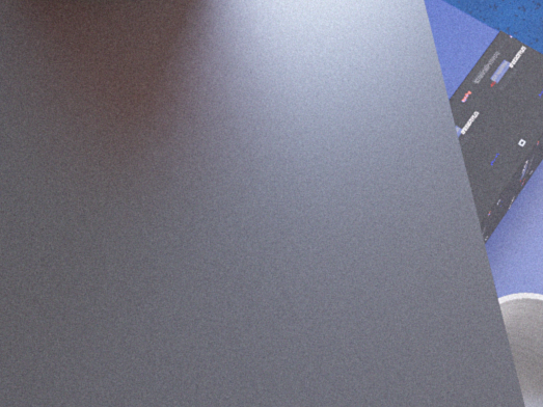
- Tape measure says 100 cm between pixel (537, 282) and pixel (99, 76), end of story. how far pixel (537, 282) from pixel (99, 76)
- It comes to 100 cm.
